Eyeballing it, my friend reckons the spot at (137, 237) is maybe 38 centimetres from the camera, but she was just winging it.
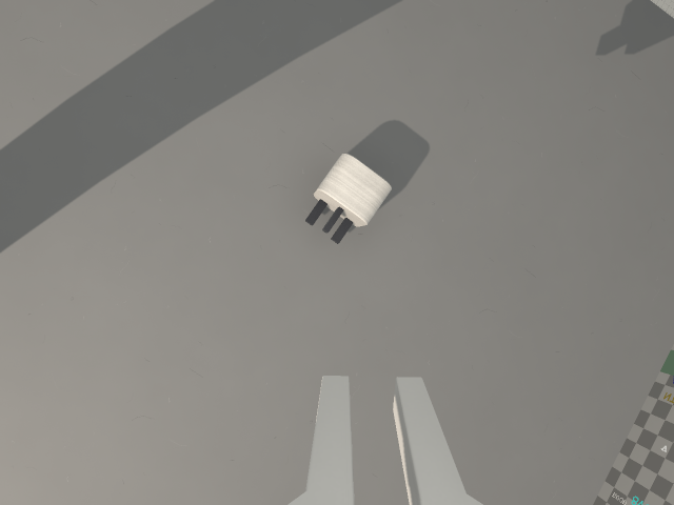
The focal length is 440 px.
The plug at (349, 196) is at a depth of 28 centimetres.
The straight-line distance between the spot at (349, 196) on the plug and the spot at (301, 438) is 18 centimetres.
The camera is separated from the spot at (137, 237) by 30 centimetres.
